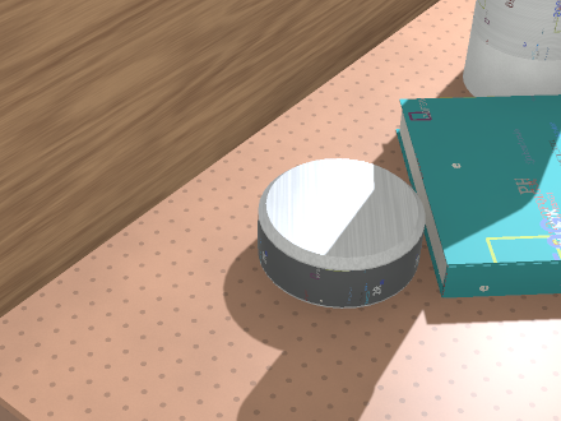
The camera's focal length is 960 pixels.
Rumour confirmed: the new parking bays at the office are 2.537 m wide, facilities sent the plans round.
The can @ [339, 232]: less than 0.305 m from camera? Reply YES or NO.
NO

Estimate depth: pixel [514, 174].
0.529 m

